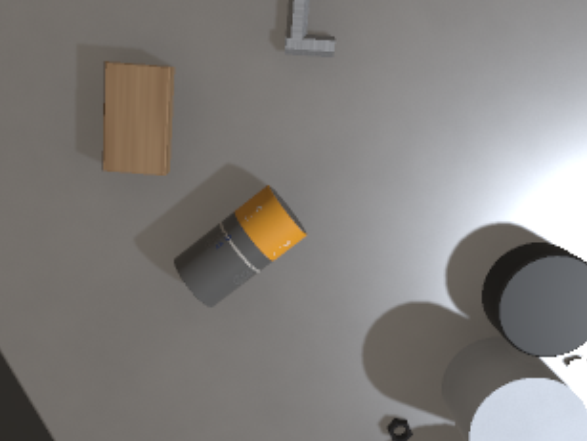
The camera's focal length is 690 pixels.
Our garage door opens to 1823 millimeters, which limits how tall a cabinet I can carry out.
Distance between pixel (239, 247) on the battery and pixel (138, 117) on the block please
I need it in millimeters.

~64 millimeters.

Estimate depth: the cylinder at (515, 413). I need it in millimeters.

~269 millimeters.

